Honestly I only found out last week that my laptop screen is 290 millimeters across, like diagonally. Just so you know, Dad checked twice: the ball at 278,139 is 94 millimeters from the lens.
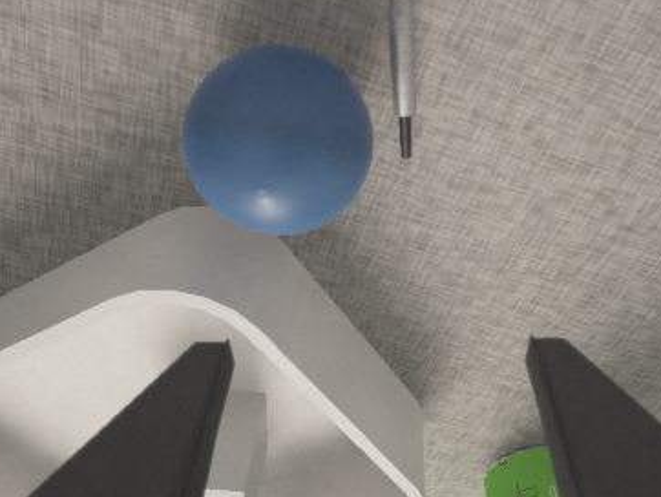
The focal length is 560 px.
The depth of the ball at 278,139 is 94 millimeters.
